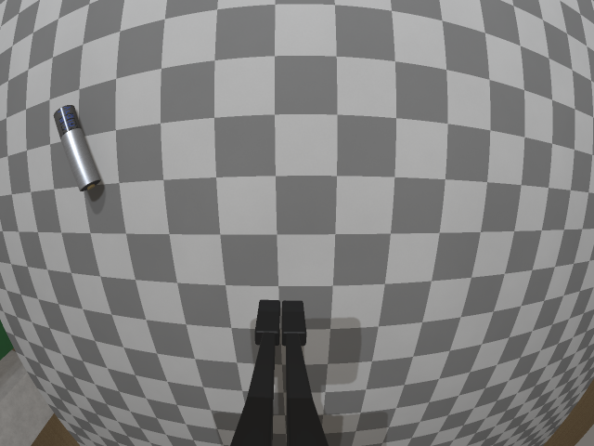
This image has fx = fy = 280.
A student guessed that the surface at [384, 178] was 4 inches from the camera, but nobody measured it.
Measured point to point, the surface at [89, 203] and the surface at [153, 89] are 3 inches apart.
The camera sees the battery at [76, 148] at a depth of 5 inches.
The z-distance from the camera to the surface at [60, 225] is 6 inches.
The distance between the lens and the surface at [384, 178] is 5 inches.
